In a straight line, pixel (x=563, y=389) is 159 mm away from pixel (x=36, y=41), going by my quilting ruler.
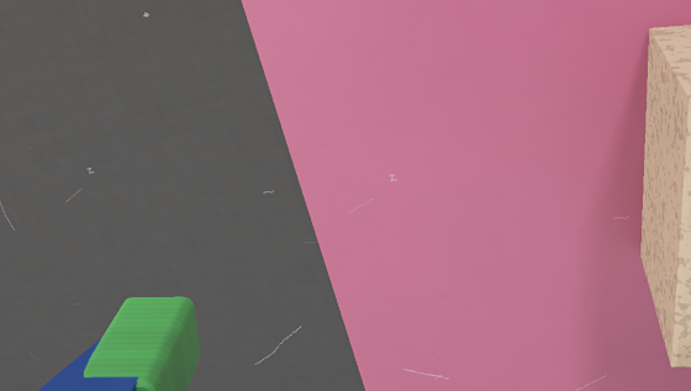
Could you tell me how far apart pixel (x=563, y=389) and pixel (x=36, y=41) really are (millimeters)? 159 mm
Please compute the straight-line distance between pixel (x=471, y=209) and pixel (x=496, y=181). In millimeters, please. 9 mm
